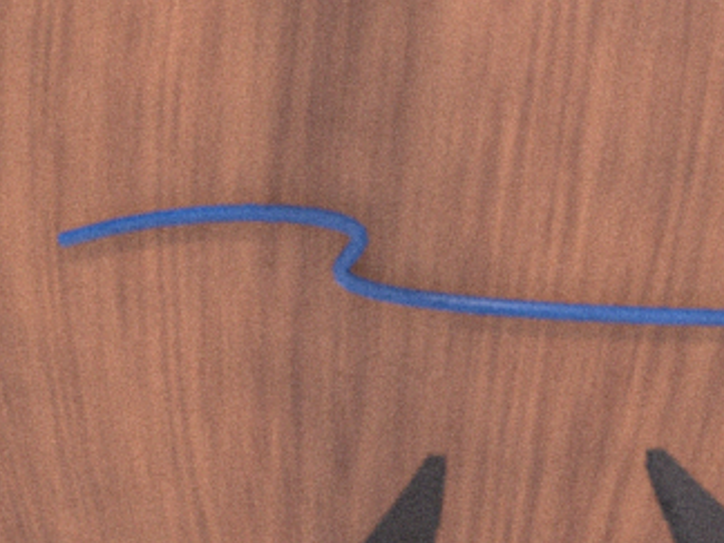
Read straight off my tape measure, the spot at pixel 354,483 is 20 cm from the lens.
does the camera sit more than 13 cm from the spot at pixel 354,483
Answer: yep
